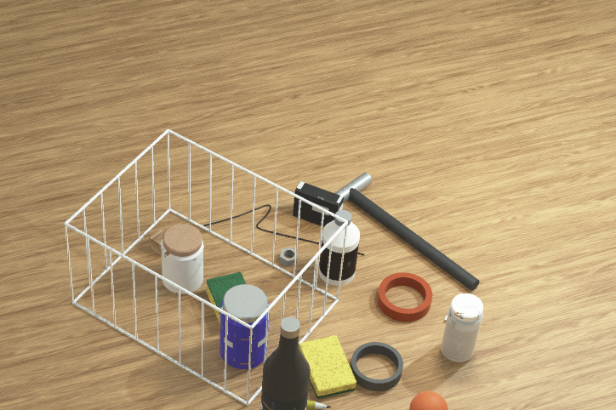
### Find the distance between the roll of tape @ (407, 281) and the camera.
8.5 feet

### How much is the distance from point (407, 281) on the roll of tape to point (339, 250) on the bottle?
0.5 feet

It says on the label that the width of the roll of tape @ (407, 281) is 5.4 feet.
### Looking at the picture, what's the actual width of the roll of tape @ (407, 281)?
About 0.3 feet, going by the photo. Is 5.4 feet a typo?

